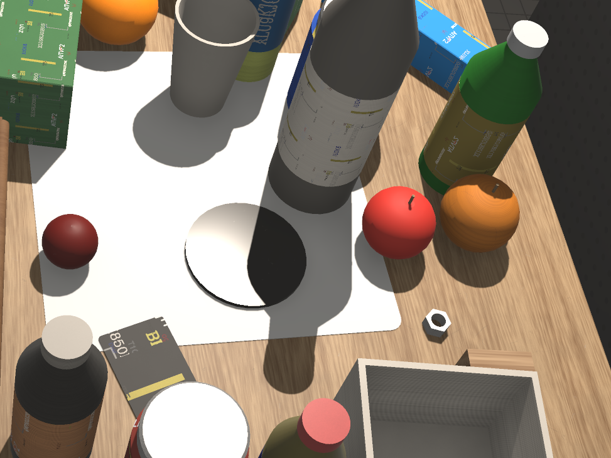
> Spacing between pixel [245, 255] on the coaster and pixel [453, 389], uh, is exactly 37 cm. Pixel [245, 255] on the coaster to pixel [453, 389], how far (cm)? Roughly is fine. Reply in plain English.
Straight line: 37 cm.
